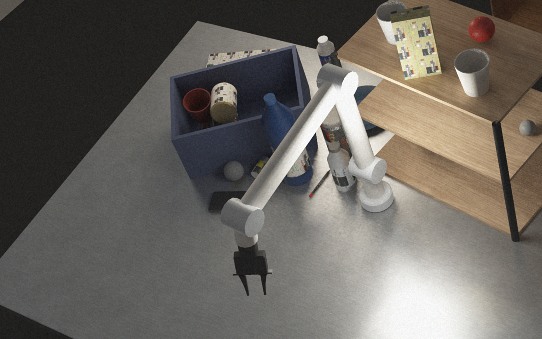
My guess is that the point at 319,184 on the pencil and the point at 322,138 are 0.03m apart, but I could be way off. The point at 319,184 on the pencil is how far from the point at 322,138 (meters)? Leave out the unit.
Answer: 0.18
